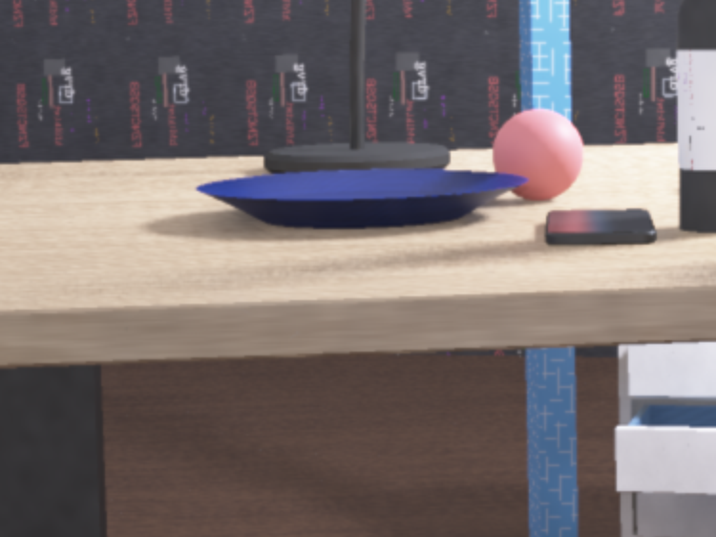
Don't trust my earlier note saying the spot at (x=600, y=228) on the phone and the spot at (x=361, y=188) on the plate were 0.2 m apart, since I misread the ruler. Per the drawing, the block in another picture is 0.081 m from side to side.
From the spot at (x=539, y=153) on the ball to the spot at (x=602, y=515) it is 1.9 m.
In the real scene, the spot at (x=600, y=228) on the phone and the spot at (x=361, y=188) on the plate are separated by 0.3 m, point to point.
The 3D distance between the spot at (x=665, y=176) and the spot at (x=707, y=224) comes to 0.4 m.
